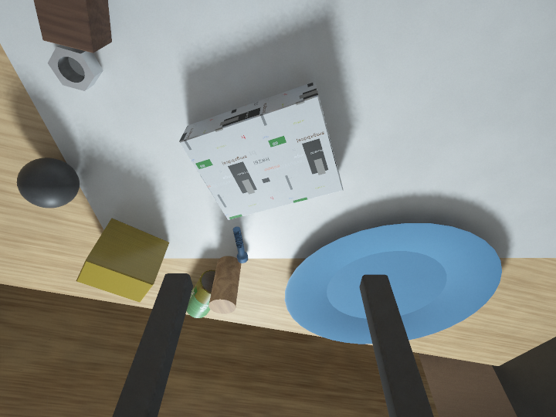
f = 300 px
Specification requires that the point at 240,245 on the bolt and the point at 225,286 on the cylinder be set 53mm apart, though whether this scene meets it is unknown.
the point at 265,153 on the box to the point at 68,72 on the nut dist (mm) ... 149
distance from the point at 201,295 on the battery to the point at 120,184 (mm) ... 153
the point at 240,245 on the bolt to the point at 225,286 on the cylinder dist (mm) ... 46
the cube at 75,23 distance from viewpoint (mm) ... 176
